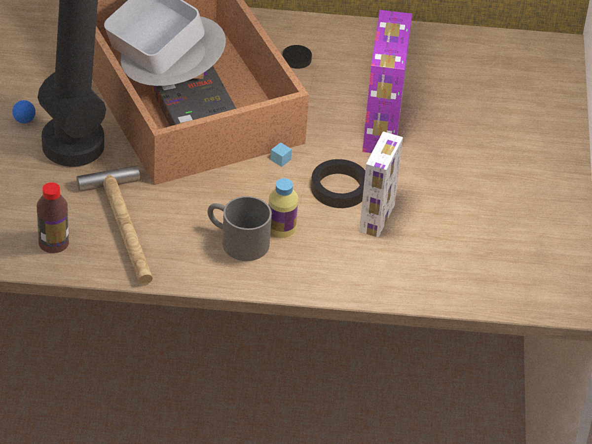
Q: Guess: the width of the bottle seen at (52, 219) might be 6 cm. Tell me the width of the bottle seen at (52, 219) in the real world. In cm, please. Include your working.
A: Depth ≈ 344.5 cm
Endpoints: (37, 218), (67, 217)
Size in the image = √((67 - 37)² + (218 - 217)²) = 30 px
Focal length ≈ 2020 px
True size = depth · size in the image / focal length = 344.5 · 30 / 2020 = 5.1 cm
